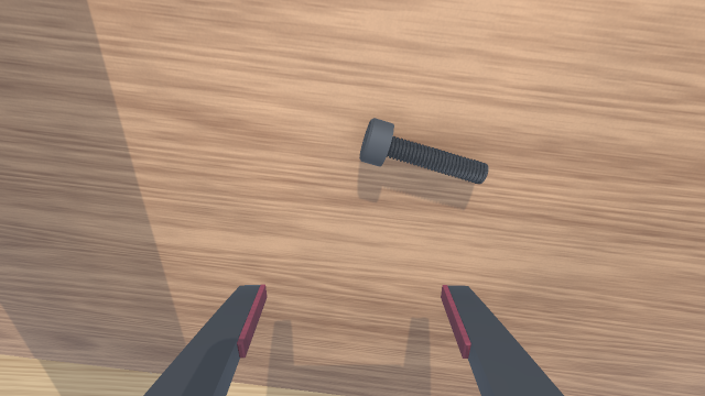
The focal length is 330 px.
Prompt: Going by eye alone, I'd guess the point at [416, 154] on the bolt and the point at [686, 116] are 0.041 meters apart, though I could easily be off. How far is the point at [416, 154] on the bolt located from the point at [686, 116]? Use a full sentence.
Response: A straight line from the point at [416, 154] on the bolt to the point at [686, 116] would be 0.089 meters long.

